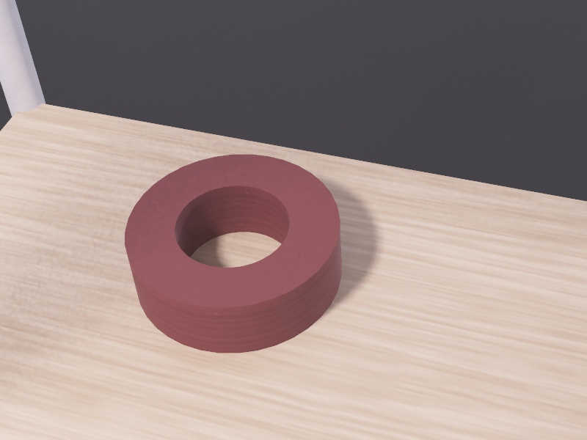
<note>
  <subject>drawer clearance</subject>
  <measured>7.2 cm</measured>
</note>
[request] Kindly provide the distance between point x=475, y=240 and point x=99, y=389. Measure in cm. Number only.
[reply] 11.6
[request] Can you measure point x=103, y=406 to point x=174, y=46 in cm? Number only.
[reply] 69.9
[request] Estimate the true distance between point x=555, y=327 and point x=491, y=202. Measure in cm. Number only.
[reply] 5.1
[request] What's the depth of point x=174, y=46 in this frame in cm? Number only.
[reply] 92.4
